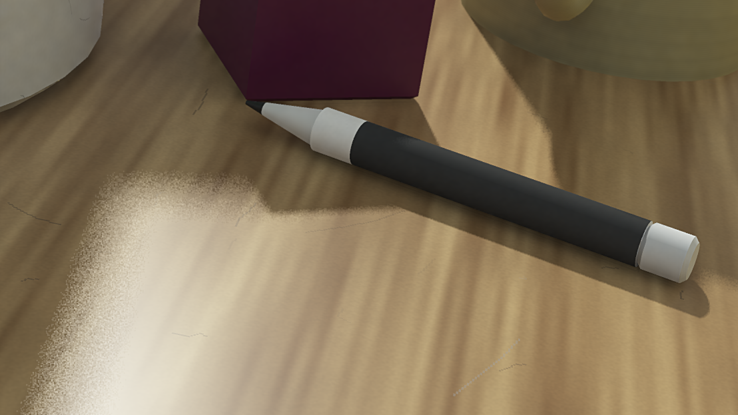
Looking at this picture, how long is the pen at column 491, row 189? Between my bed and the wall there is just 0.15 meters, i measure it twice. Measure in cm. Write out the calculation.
Depth ~ 30.3 cm
Opposite edges: (245, 101), (695, 262)
Size in pixels = sqrt((695 - 245)**2 + (262 - 101)**2) = 478 px
Focal length ~ 1520 px
True size = depth * size in pixels / focal length = 30.3 * 478 / 1520 = 9.5 cm
